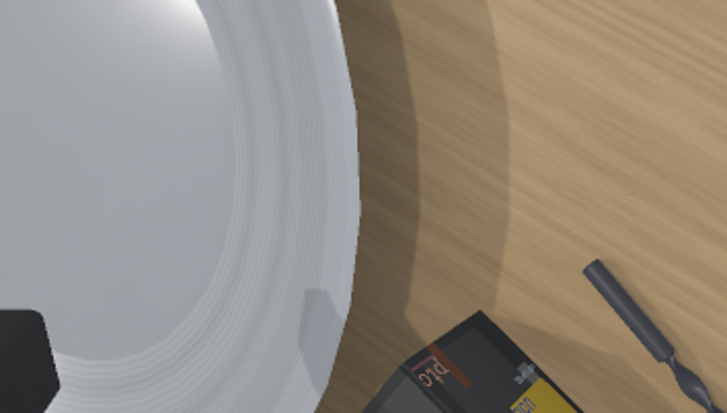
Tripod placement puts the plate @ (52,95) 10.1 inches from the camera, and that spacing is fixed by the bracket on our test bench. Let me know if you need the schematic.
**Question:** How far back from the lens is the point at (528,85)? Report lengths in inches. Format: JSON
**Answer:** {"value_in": 7.1}

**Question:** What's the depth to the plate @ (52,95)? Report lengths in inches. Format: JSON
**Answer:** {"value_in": 10.1}

